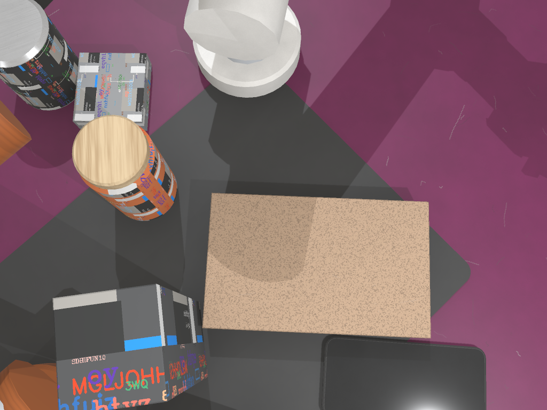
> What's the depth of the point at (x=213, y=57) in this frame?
approximately 595mm
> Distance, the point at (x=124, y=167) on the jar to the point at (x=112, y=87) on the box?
approximately 171mm
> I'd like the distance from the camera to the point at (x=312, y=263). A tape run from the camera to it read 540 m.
540 m can't be right. It looks like about 543mm.
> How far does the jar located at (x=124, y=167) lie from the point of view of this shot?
approximately 462mm
